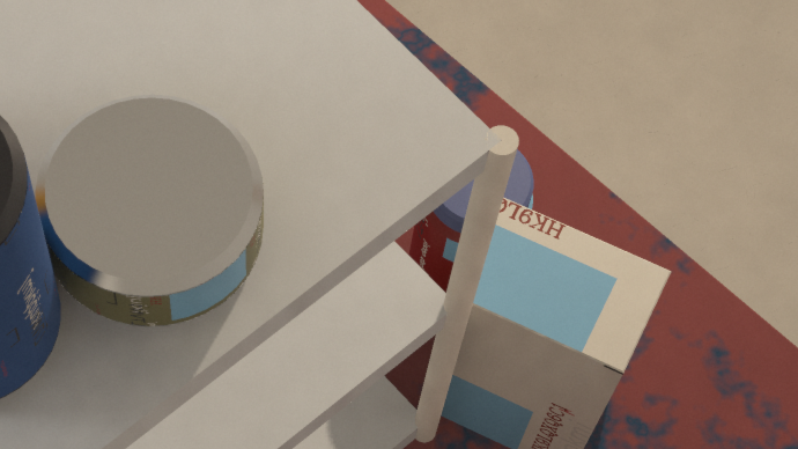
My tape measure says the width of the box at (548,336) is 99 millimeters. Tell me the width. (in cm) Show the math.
True size = 9.9 cm (given)
No estimate is needed, so the answer is 9.9 cm.
